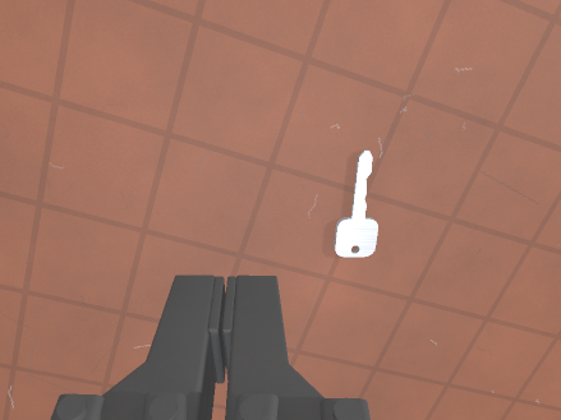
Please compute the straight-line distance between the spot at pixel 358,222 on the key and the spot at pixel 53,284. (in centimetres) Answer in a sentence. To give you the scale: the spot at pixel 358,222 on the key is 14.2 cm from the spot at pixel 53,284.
Going straight from the spot at pixel 358,222 on the key to the spot at pixel 53,284 covers 14.2 cm.
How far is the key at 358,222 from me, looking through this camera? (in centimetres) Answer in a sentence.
Relative to the camera, the key at 358,222 sits at a depth of 20.6 cm.
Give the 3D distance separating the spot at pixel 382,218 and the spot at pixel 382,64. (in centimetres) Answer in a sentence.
A string stretched from the spot at pixel 382,218 to the spot at pixel 382,64 would measure 6.7 cm.
